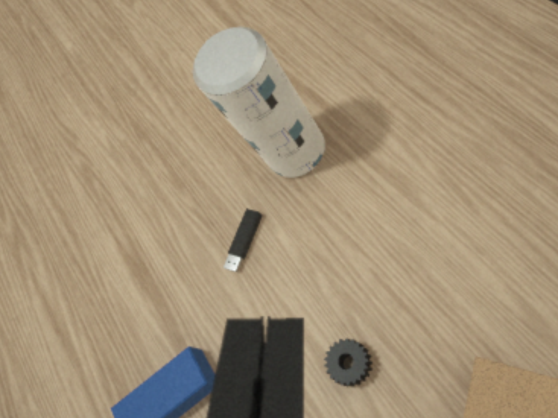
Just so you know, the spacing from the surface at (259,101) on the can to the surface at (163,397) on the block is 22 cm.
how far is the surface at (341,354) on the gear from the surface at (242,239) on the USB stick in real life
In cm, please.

I get 12.3 centimeters.

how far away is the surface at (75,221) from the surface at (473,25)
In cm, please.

40 centimeters

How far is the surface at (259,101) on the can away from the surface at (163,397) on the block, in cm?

22 centimeters, going by the figure you gave.

